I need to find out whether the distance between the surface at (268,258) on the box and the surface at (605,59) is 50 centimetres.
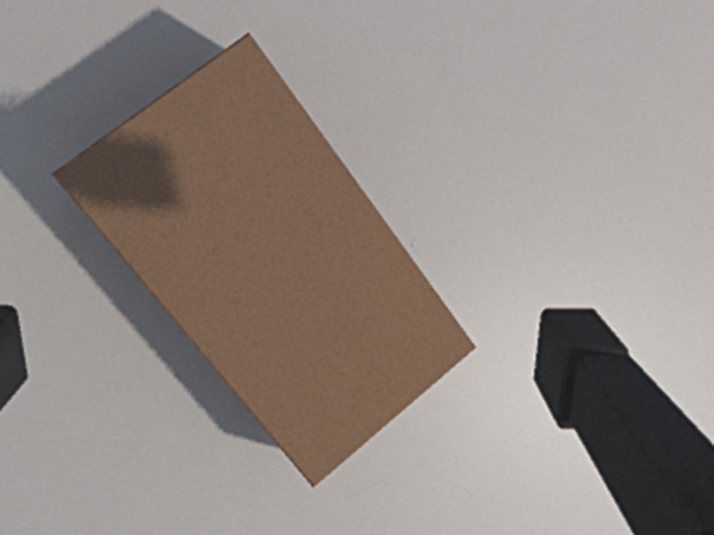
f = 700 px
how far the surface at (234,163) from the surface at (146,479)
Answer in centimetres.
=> 10.5 centimetres
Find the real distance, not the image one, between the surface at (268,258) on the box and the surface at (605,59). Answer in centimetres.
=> 14.7 centimetres
